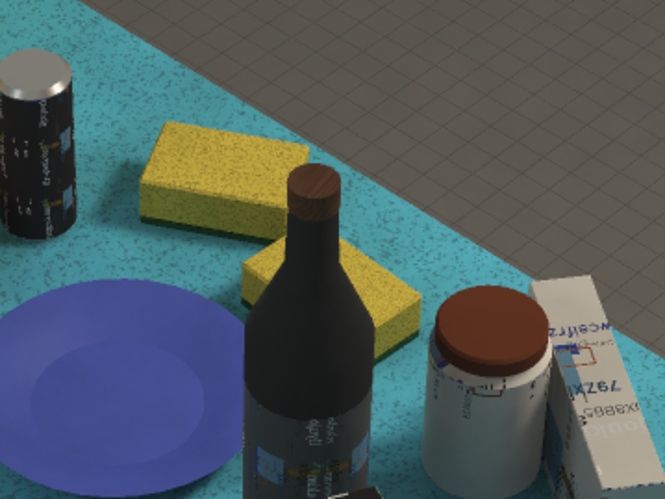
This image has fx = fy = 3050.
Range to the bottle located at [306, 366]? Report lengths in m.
It's about 1.74 m away.
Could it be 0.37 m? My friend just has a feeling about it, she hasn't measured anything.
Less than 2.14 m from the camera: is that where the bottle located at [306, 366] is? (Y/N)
Y
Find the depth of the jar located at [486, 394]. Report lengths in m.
Depth: 1.86 m.
